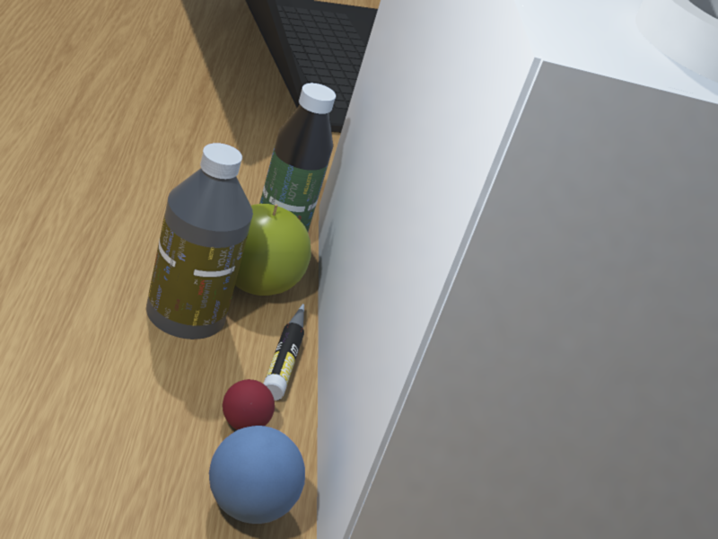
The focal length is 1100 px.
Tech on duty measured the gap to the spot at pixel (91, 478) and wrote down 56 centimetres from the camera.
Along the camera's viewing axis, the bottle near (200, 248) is 62.5 centimetres out.
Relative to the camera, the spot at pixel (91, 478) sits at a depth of 56 centimetres.
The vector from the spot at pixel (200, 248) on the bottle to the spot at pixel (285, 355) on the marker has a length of 8.5 centimetres.
